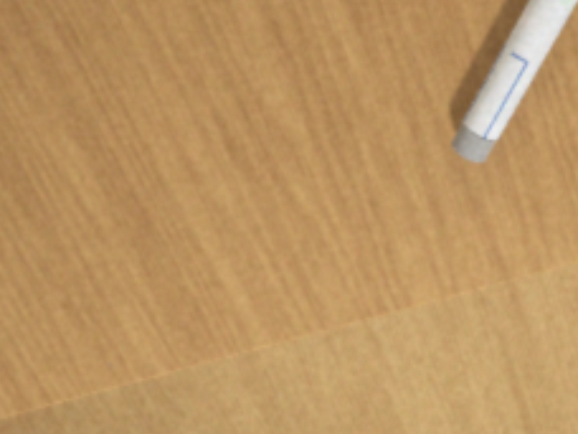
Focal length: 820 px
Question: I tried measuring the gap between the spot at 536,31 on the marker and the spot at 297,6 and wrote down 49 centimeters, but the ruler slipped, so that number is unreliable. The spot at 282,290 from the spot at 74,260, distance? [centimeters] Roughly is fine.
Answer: Close to 10 centimeters.

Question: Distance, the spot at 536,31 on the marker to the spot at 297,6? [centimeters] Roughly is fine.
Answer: That's roughly 10 centimeters.

